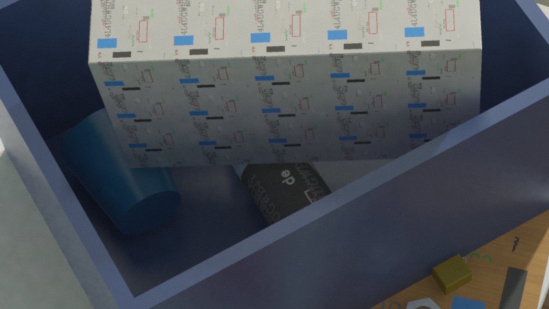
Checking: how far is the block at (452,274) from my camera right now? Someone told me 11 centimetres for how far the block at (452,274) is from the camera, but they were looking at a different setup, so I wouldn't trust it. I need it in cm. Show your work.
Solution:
True size ~ 2.9 cm
Edges: (437, 282), (466, 265)
Size in the image = sqrt((466 - 437)**2 + (282 - 265)**2) = 34 px
Focal length ~ 1780 px
Distance from the camera = focal length * true size / size in the image = 1780 * 2.9 / 34 = 151.8 cm
